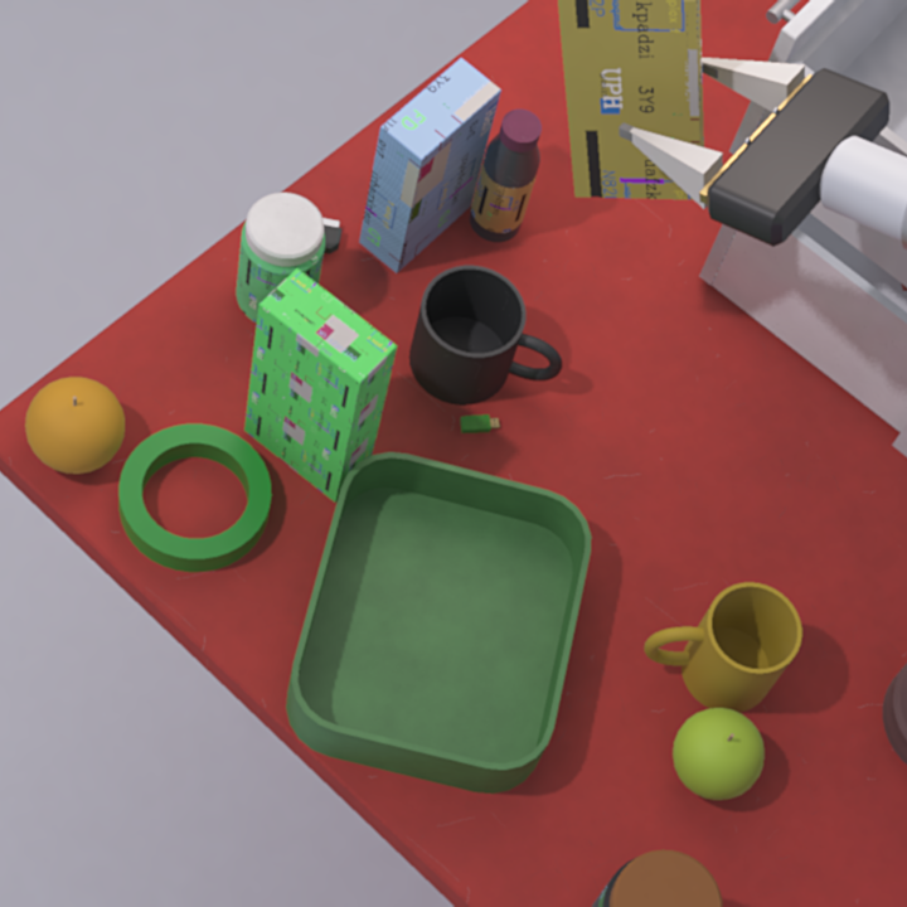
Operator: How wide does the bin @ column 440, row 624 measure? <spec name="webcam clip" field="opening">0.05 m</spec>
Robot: 0.19 m
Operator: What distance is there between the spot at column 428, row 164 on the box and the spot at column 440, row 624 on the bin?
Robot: 0.33 m
